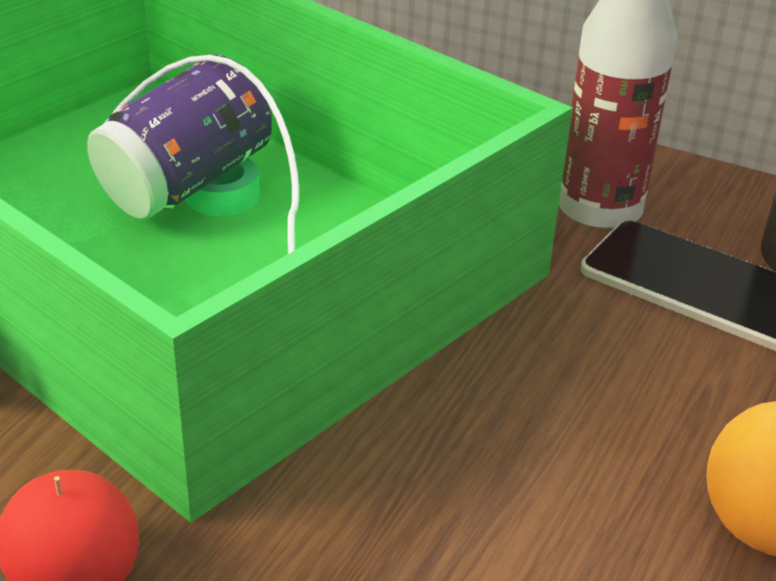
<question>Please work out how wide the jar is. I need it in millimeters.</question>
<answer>69 mm</answer>
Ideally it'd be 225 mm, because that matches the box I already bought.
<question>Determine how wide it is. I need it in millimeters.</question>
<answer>69 mm</answer>
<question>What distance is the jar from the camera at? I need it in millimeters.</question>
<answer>766 mm</answer>
